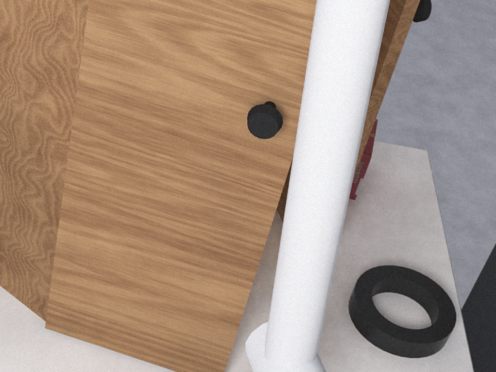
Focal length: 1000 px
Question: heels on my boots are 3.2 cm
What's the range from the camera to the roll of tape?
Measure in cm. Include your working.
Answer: Physical span ≈ 11.3 cm
Endpoints: (354, 287), (450, 335)
Apparent span = √((450 - 354)² + (335 - 287)²) = 107 px
Distance from the camera = focal length · physical span / apparent span = 1000 · 11.3 / 107 = 105.6 cm
